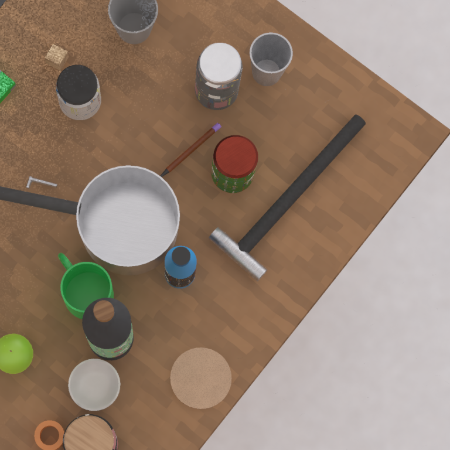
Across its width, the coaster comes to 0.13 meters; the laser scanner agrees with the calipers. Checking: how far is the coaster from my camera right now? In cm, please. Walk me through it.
Real size ~ 13.0 cm, as given
Opposite edges: (170, 378), (231, 378)
Size in the image = 231 - 170 = 61 px
Focal length ~ 1380 px
Depth = focal length * real size / size in the image = 1380 * 13.0 / 61 = 294.1 cm
